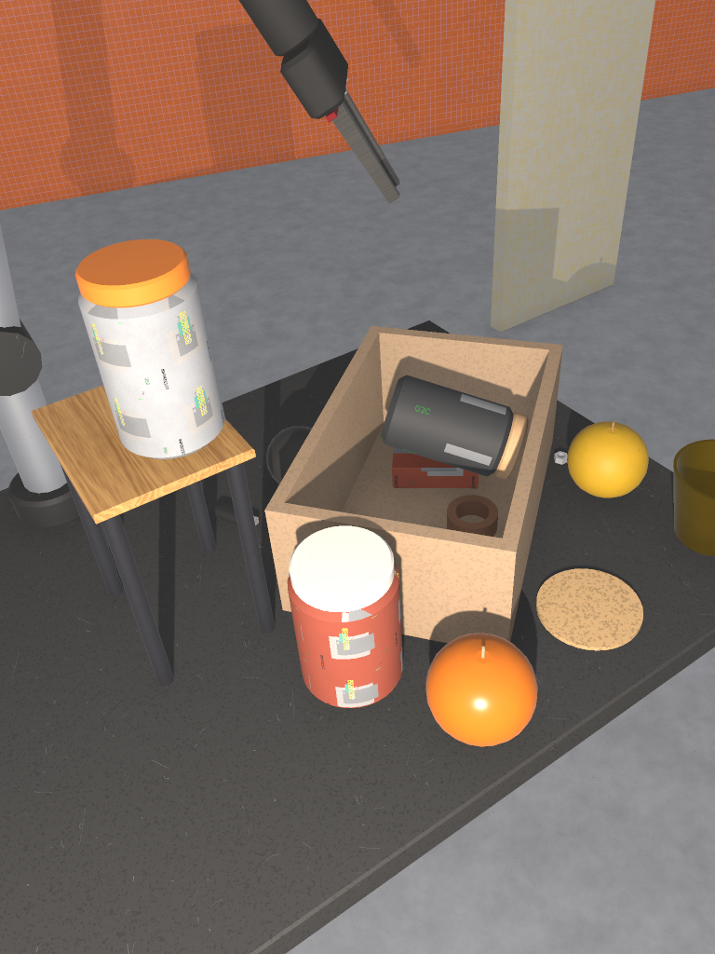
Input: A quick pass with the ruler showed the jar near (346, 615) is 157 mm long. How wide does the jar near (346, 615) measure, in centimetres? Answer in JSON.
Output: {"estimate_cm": 8.7}
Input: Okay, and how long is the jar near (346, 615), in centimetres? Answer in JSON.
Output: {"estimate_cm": 15.7}
